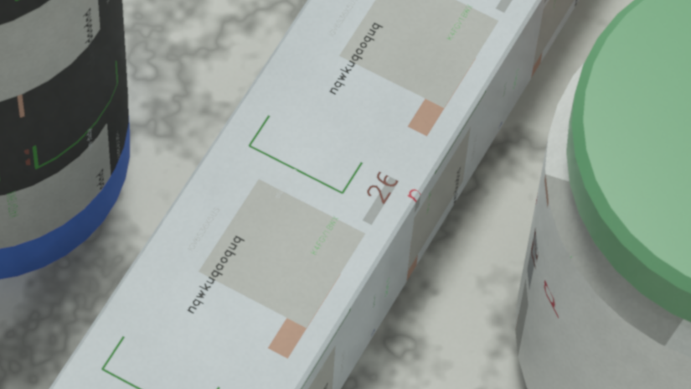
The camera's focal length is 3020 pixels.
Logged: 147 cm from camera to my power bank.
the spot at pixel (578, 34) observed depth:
70 cm
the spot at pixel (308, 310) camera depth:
62 cm
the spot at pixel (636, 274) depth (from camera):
57 cm
